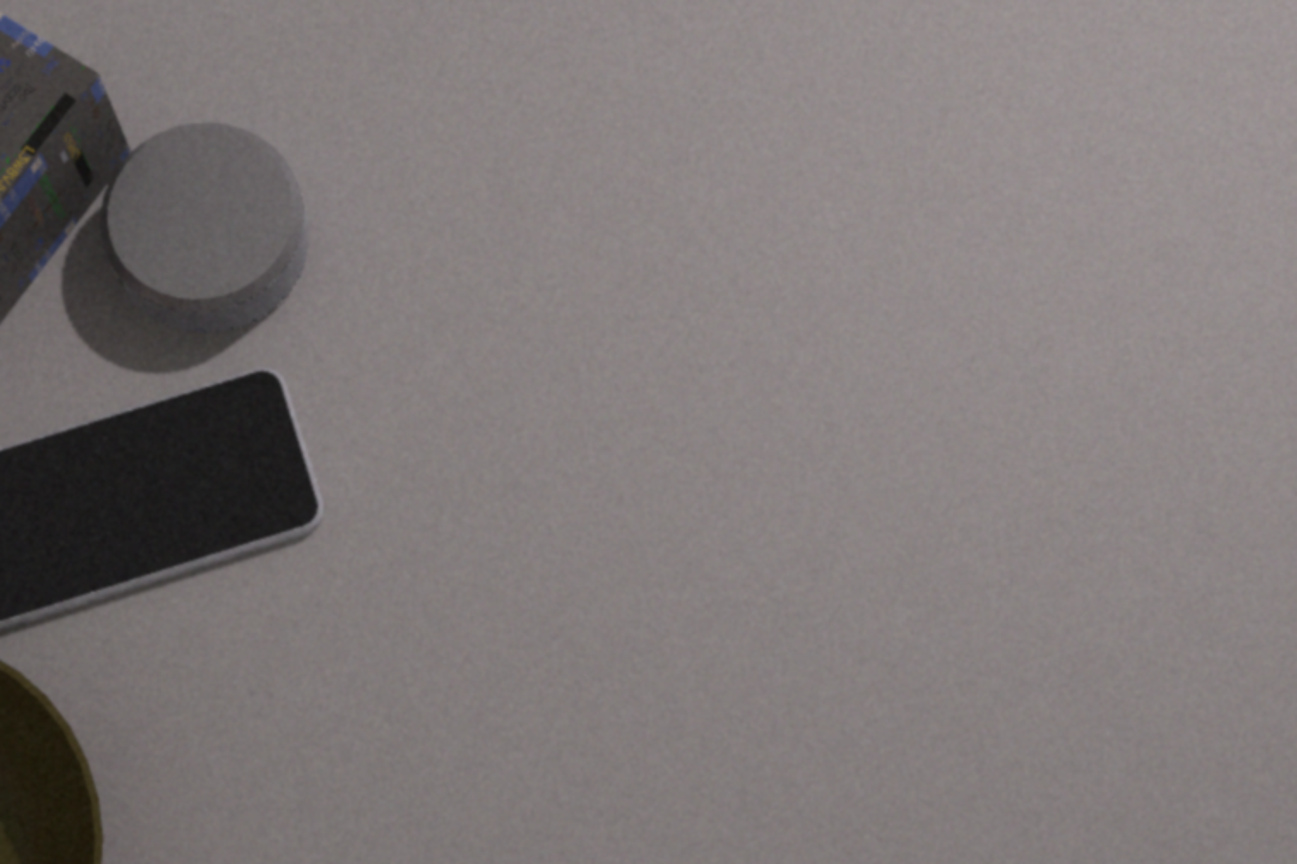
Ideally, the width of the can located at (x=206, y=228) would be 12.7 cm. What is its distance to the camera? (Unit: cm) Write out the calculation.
Real size ~ 8.4 cm
Endpoints: (115, 272), (297, 181)
Size in the image = sqrt((297 - 115)**2 + (272 - 181)**2) = 203 px
Focal length ~ 1980 px
Distance from the camera = focal length * real size / size in the image = 1980 * 8.4 / 203 = 81.9 cm
